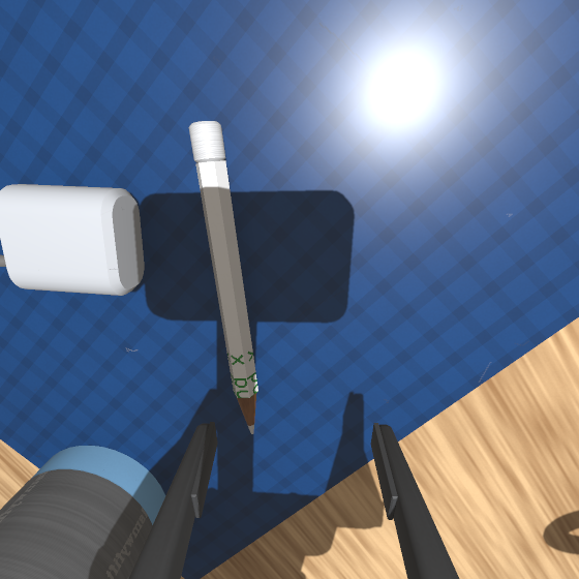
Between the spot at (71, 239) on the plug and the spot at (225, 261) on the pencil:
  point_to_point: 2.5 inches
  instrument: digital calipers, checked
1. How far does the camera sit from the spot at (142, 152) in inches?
6.4 inches
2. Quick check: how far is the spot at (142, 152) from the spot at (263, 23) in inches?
2.9 inches
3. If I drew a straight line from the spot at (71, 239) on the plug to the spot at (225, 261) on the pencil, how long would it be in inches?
2.5 inches
